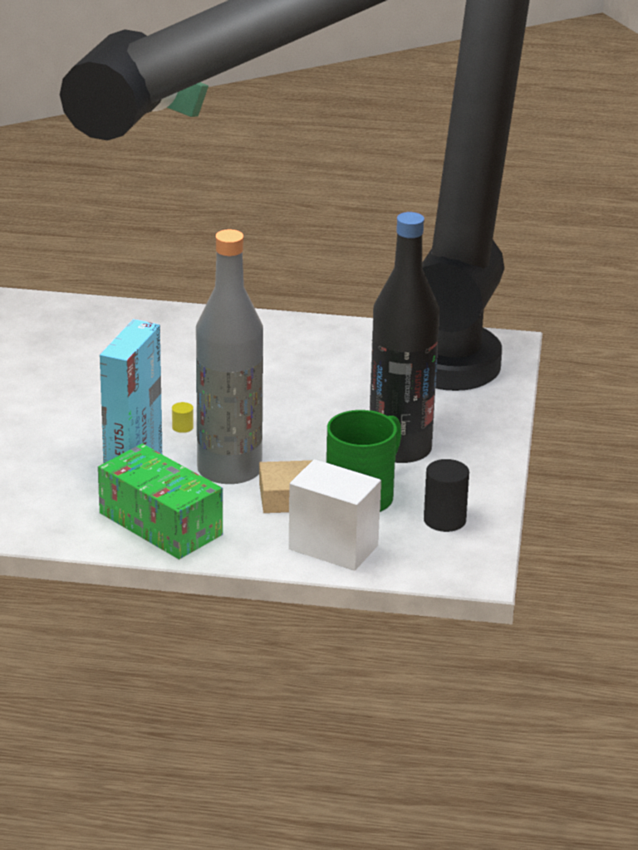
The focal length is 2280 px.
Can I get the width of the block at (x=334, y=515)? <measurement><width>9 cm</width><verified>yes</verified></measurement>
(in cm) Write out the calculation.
True size = 9.0 cm (as stated)
Answer: 9.0 cm
